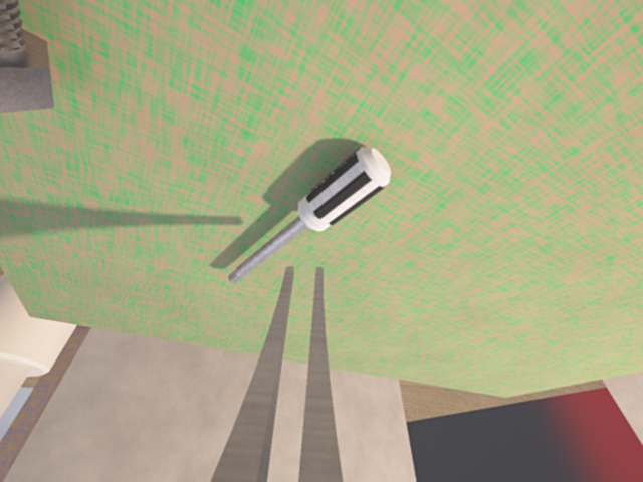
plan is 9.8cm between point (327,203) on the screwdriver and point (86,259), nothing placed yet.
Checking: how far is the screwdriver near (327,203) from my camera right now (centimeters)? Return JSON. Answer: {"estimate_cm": 11.5}
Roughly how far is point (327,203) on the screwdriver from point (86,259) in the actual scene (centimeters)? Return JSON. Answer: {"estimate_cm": 16.9}
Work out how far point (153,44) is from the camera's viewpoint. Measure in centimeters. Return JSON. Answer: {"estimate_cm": 8.7}
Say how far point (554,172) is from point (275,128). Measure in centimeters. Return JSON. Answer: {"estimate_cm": 12.8}
